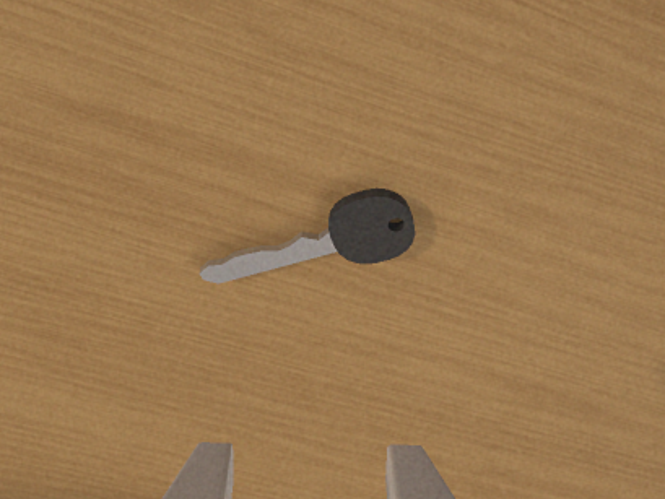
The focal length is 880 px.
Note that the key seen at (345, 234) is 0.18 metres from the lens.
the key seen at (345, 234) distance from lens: 0.18 metres
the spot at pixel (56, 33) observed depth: 0.153 metres
